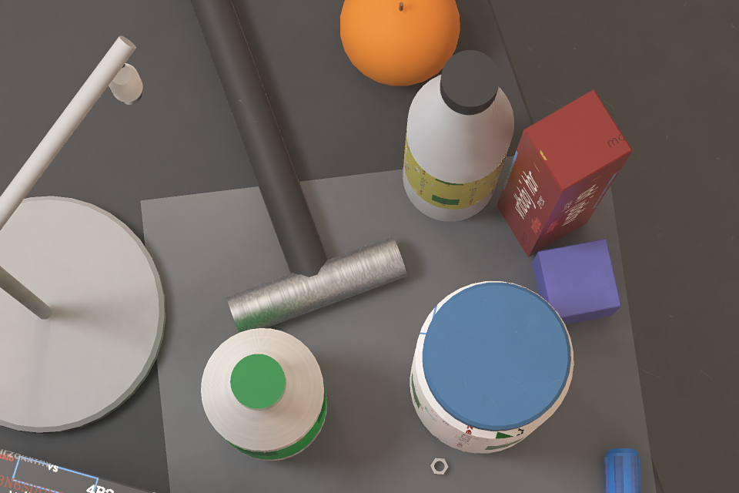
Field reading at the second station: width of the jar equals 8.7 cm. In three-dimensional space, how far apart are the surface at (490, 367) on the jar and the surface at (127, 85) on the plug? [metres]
0.249

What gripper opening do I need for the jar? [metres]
0.087

